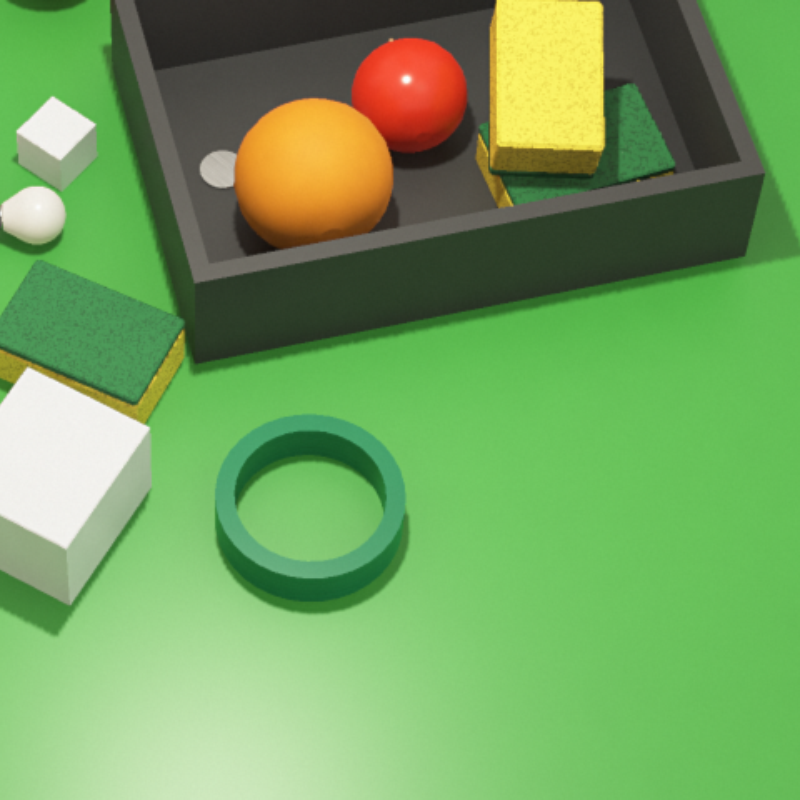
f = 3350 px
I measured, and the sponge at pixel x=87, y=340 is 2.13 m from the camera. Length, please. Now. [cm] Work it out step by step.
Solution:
Depth = 213.0 cm (given)
Edge pixels: (3, 311), (168, 380)
Apparent span = √((168 − 3)² + (380 − 311)²) = 179 px
Actual span = depth × apparent span / focal length = 213.0 × 179 / 3350 = 11.4 cm
